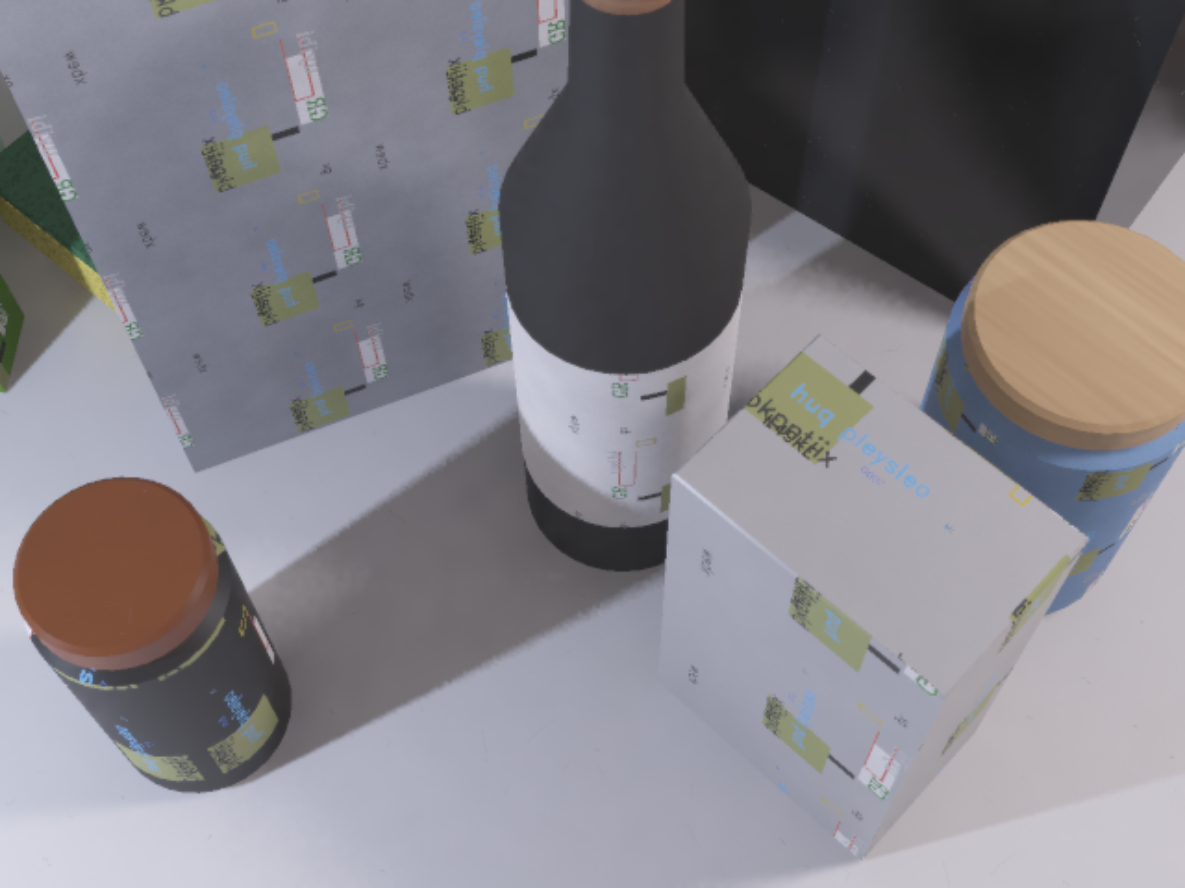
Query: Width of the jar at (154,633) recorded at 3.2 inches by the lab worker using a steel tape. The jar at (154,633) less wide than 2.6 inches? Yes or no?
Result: No.
